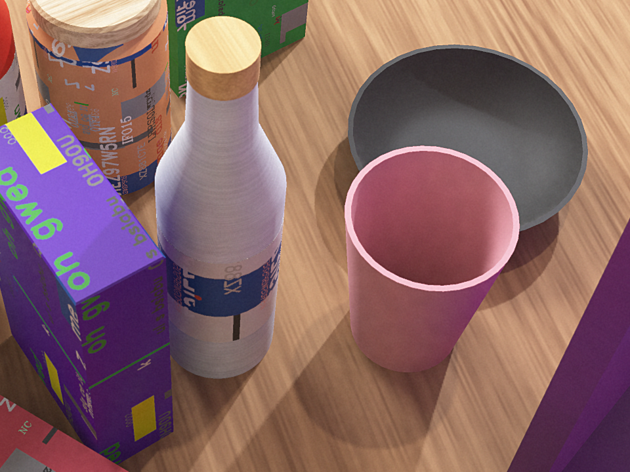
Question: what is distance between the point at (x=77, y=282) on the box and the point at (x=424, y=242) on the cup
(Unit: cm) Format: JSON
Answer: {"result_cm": 23.9}

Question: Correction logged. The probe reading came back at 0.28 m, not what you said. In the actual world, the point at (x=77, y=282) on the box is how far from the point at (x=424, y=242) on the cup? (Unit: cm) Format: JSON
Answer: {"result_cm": 28}

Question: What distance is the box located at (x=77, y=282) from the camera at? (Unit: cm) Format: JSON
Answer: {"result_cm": 61.5}

